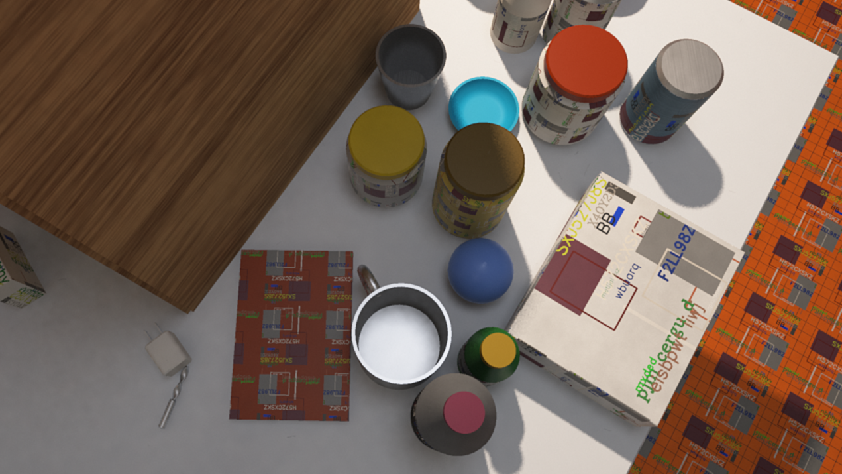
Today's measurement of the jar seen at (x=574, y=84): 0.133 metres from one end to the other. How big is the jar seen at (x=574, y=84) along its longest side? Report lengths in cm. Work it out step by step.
Real size = 13.3 cm (given)
No estimate is needed, so the answer is 13.3 cm.
